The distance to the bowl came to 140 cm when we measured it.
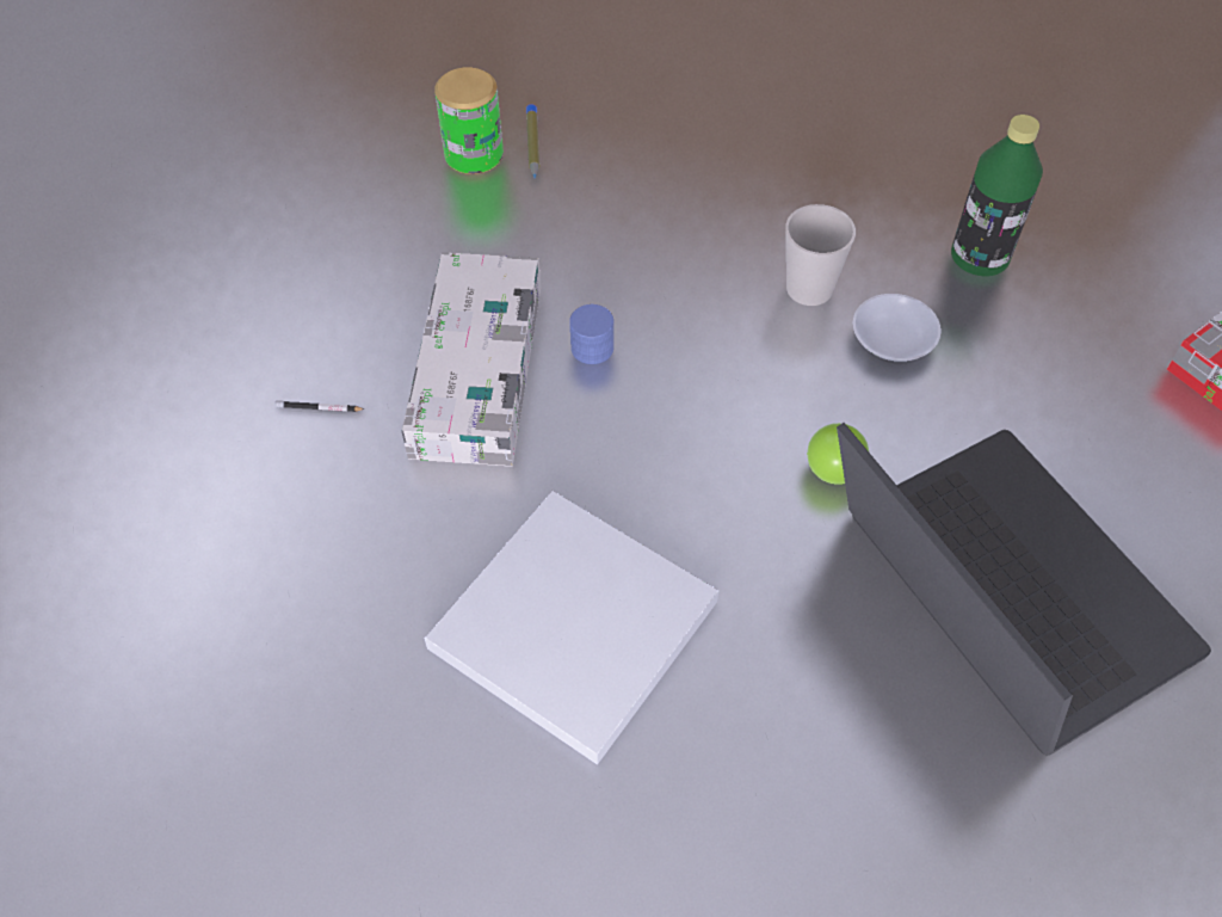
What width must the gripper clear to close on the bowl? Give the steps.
Distance: about 140.0 cm, as given
Endpoints: (853, 327), (939, 327)
Size in pixels = 939 - 853 = 86 px
Focal length: about 1260 px
Actual size = distance * size in pixels / focal length = 140.0 * 86 / 1260 = 9.6 cm
